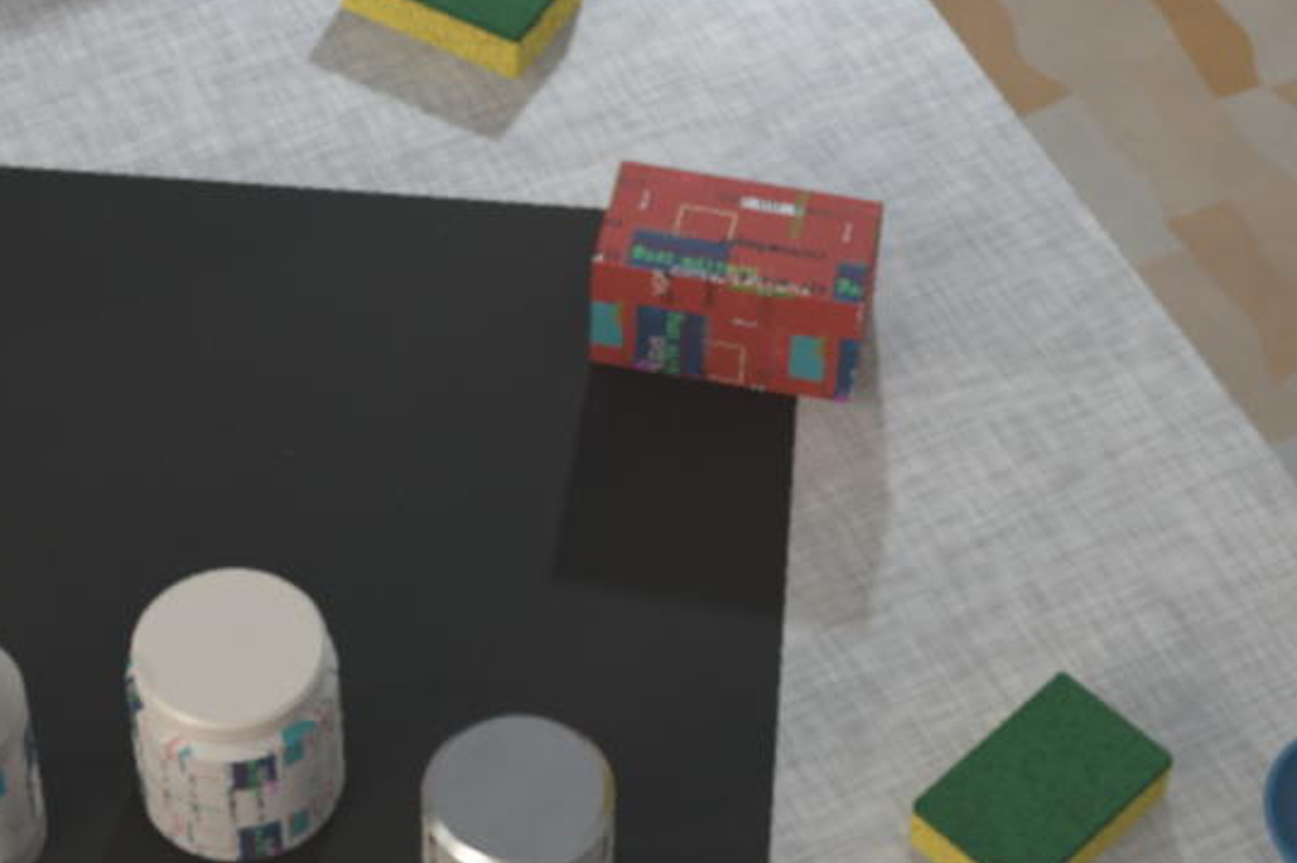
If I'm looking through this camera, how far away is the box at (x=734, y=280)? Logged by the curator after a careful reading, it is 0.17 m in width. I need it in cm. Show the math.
Physical size = 17.0 cm (as stated)
Opposite edges: (594, 257), (872, 304)
Apparent size = √((872 - 594)² + (304 - 257)²) = 282 px
Focal length ≈ 3820 px
Depth = focal length · physical size / apparent size = 3820 · 17.0 / 282 = 230.3 cm
